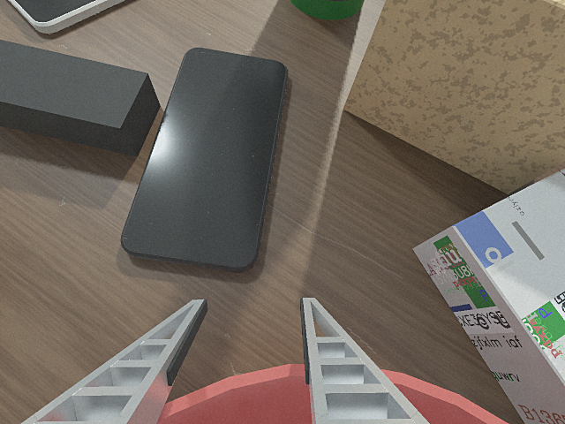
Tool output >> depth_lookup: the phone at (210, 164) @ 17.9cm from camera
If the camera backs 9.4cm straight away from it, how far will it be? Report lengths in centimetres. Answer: 27.3cm
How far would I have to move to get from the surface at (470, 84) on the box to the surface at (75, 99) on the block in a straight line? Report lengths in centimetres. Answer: roughly 20.1cm
